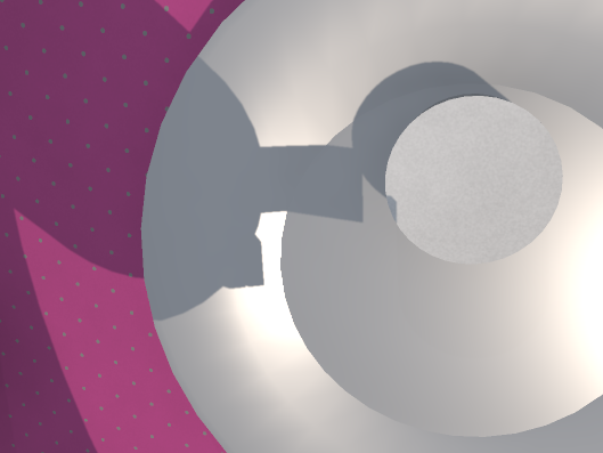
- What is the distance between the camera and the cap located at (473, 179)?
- approximately 13.4cm
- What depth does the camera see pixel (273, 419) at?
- approximately 18.7cm
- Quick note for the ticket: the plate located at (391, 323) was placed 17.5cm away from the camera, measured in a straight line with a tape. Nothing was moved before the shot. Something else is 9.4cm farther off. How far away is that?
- 26.9cm
